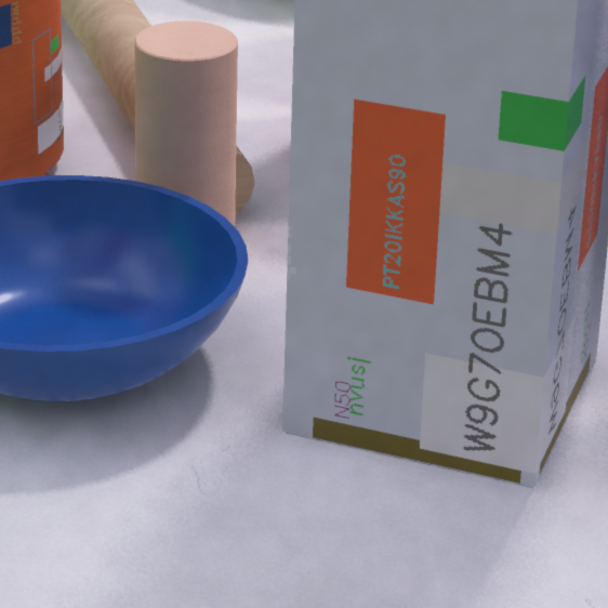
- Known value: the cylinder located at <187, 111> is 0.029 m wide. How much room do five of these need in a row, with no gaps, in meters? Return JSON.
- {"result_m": 0.145}
